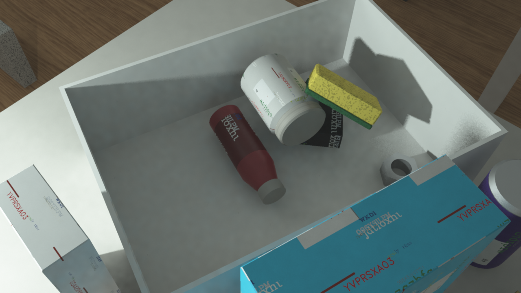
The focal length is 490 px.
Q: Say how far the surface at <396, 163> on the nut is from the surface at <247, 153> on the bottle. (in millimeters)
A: Approximately 184 millimetres.
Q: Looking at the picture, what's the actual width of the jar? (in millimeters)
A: Approximately 64 millimetres.
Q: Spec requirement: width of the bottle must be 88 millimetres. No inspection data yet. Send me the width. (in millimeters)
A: Approximately 40 millimetres.
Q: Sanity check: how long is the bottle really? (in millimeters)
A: Approximately 134 millimetres.
